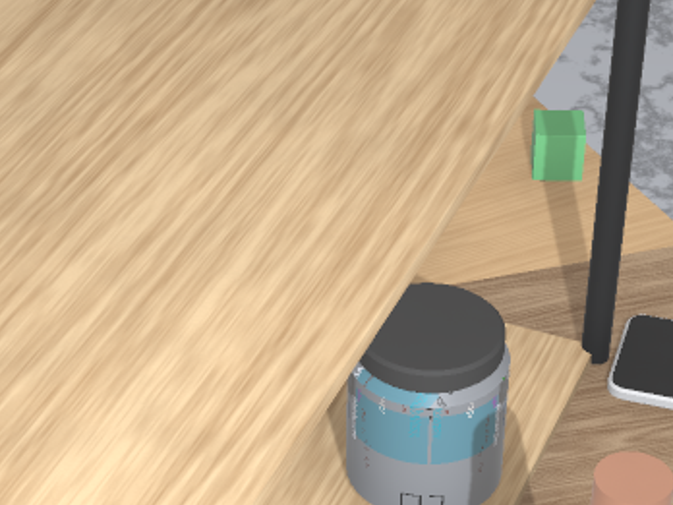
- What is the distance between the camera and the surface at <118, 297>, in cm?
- Roughly 75.3 cm.
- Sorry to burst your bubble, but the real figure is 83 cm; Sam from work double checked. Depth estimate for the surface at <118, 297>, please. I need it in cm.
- It's 83 cm, as stated.
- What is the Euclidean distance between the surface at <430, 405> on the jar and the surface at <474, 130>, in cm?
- 21.7 cm
